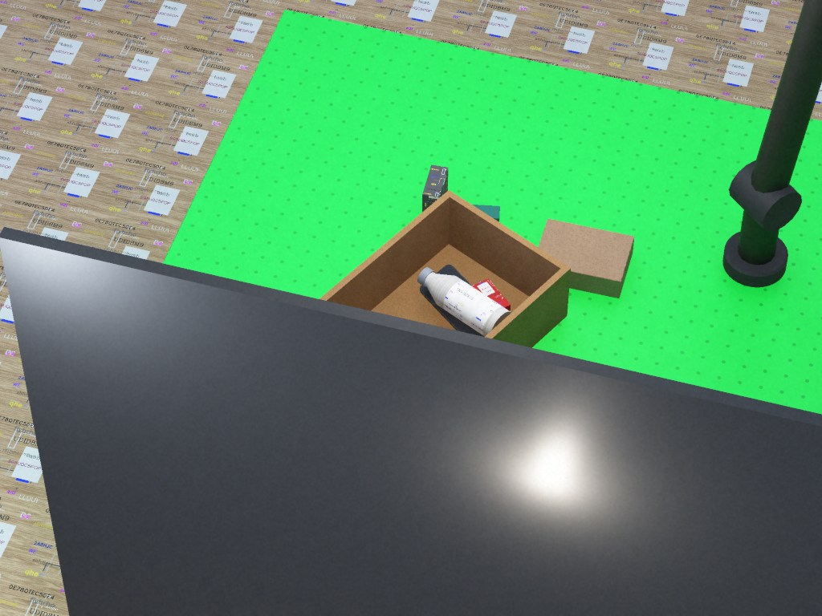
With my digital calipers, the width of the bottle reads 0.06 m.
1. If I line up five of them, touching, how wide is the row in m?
0.3 m
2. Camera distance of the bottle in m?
About 4.44 m
